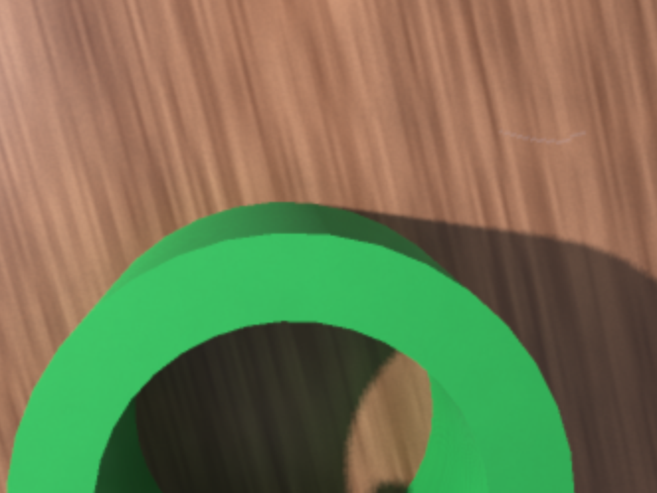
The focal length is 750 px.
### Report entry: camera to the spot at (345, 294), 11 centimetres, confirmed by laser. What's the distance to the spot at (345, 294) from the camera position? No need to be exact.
11 centimetres

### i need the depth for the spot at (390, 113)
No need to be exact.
about 14 centimetres

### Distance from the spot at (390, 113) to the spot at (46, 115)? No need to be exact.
about 7 centimetres

